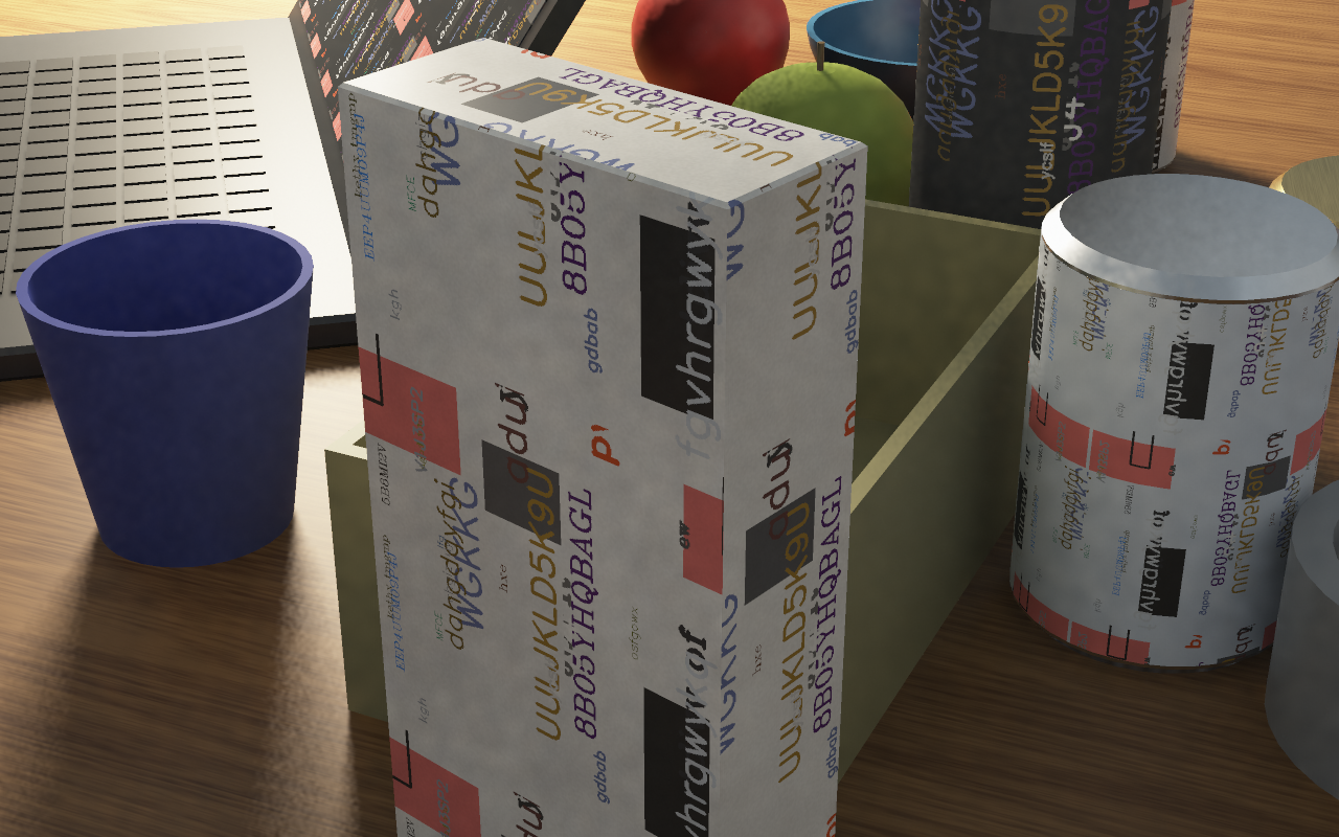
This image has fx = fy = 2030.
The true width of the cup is 0.068 meters.
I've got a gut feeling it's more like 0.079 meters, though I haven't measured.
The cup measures 0.068 meters across.
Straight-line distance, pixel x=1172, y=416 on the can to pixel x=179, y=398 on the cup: 0.251 meters.
